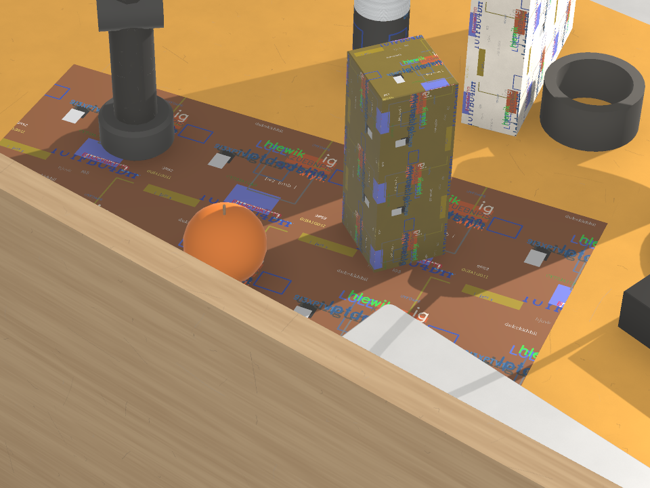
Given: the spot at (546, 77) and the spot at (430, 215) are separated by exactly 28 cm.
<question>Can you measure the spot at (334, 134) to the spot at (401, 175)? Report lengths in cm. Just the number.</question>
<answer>26</answer>
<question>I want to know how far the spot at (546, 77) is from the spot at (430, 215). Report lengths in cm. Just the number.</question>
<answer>28</answer>
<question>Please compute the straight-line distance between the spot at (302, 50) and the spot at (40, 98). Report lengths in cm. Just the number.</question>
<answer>31</answer>
